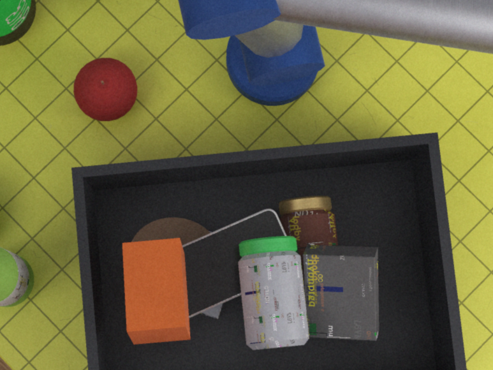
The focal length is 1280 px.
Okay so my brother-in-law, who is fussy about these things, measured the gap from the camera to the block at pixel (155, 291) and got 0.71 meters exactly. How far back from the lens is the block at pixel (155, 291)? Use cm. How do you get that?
Distance ≈ 71.0 cm (as stated)
No estimate is needed, so the answer is 71.0 cm.
